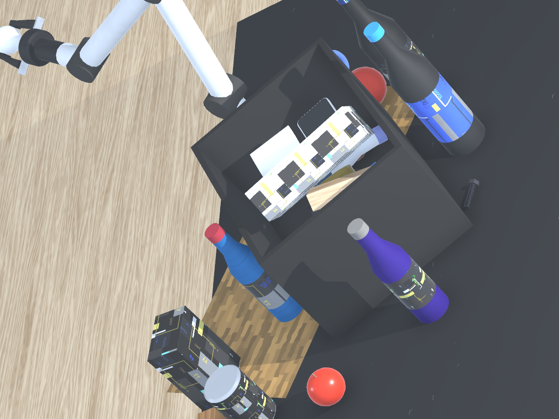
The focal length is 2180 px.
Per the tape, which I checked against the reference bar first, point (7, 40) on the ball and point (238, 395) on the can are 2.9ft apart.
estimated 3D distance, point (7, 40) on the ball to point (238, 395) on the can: 2.9ft
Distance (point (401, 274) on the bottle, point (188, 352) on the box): 1.1ft
